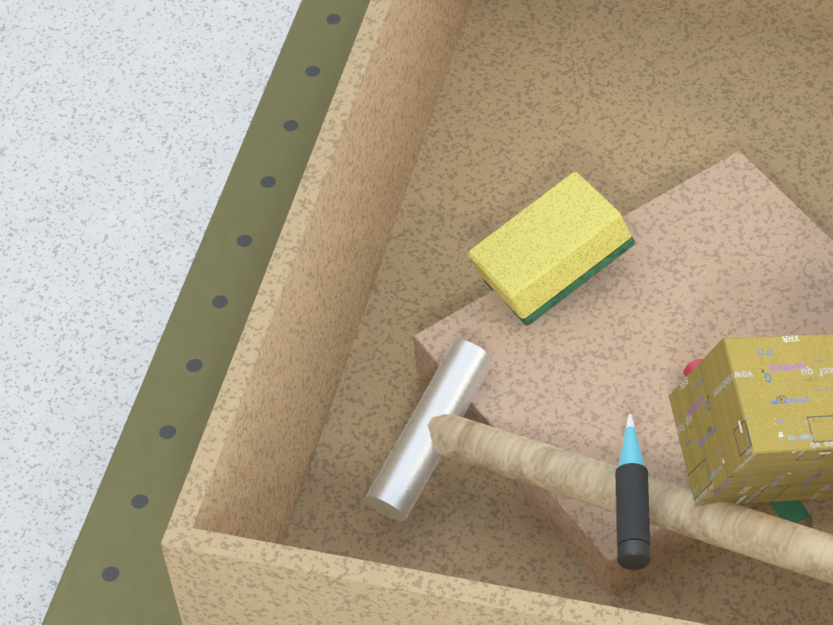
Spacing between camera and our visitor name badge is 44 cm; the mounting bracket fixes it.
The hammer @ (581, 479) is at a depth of 131 cm.
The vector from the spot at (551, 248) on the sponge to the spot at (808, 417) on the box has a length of 24 cm.
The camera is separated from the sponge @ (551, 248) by 141 cm.
